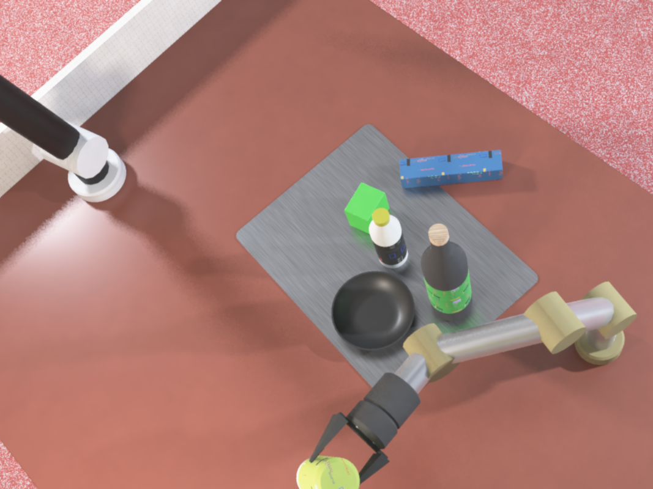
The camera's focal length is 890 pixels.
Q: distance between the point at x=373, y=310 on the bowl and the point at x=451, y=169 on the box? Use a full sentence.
In the real scene, the point at x=373, y=310 on the bowl and the point at x=451, y=169 on the box are separated by 0.31 m, point to point.

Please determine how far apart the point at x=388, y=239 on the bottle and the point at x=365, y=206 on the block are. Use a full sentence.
From the point at x=388, y=239 on the bottle to the point at x=365, y=206 on the block it is 0.12 m.

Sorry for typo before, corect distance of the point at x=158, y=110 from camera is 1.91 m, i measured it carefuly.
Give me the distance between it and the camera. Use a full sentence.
Seen from the camera, the point at x=158, y=110 lies at a depth of 1.91 m.

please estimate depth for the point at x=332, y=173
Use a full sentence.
The distance between the lens and the point at x=332, y=173 is 1.76 m.

